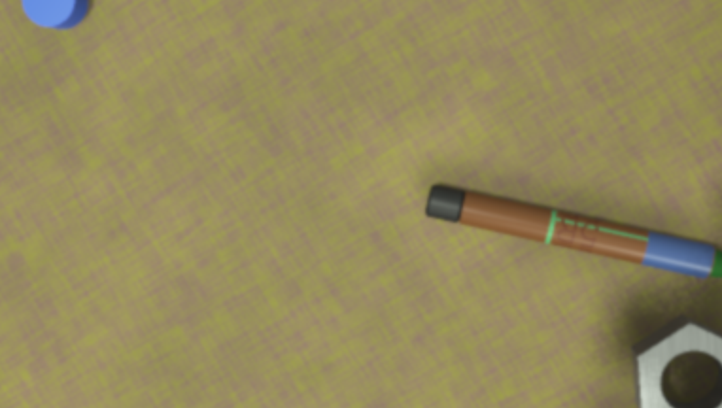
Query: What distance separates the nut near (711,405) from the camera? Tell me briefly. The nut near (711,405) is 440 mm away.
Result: Depth: 440 mm.
